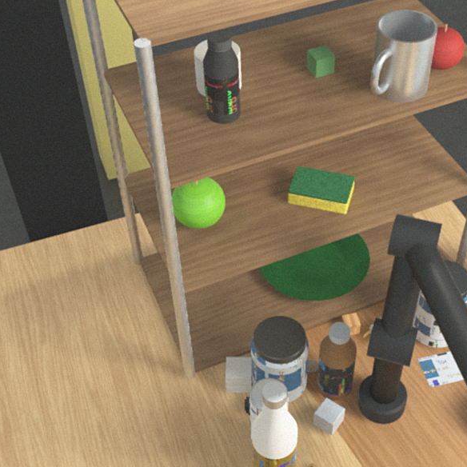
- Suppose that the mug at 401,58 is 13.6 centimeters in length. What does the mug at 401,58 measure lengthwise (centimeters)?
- 13.6 centimetres
